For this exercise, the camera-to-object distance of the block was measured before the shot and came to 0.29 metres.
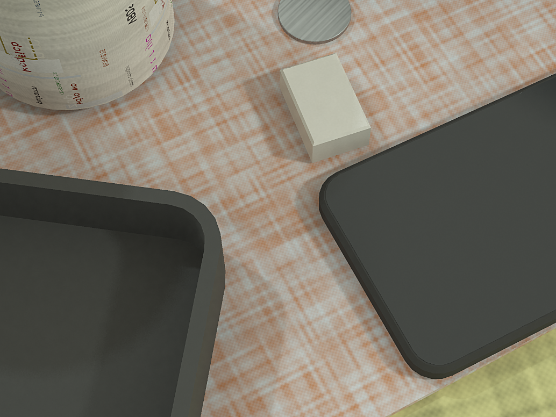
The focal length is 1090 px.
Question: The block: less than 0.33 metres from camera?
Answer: yep

